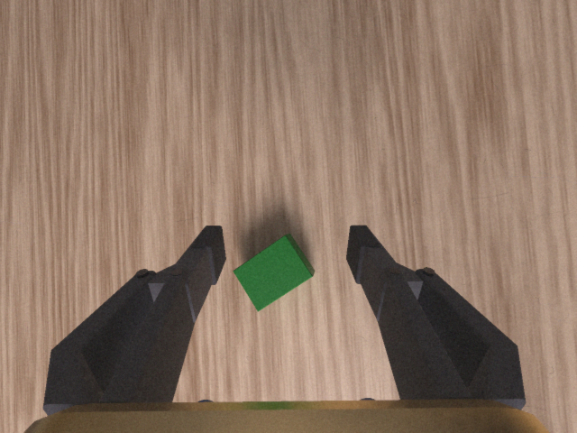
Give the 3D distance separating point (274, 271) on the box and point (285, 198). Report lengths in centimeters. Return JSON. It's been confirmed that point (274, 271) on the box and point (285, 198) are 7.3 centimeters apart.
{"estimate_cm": 7.3}

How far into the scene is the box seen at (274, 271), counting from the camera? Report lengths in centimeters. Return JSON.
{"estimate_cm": 21.2}

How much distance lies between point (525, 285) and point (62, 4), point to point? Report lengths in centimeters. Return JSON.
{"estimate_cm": 59.3}

